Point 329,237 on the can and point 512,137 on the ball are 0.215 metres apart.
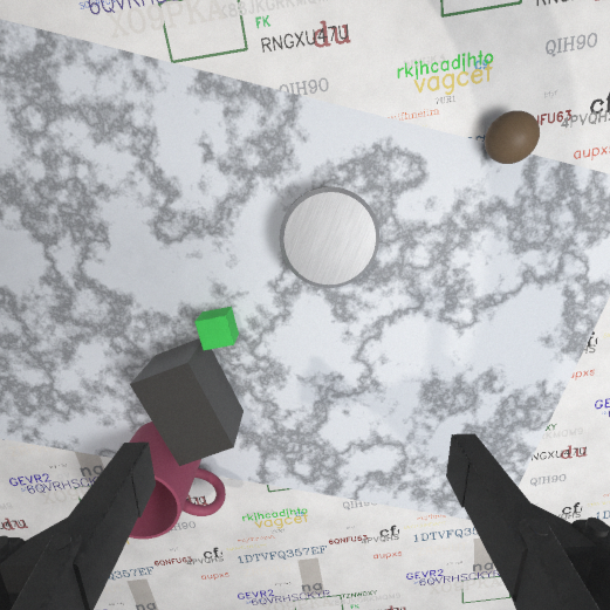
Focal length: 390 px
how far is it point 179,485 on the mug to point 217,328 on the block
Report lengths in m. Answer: 0.204
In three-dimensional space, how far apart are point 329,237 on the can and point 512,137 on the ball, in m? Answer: 0.215
